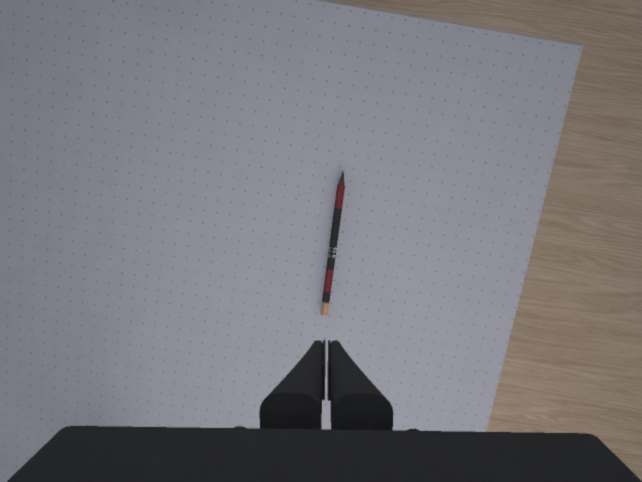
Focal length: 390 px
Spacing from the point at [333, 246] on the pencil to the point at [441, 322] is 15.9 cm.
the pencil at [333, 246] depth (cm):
43.7
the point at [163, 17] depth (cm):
40.4
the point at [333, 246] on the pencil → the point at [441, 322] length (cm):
15.9
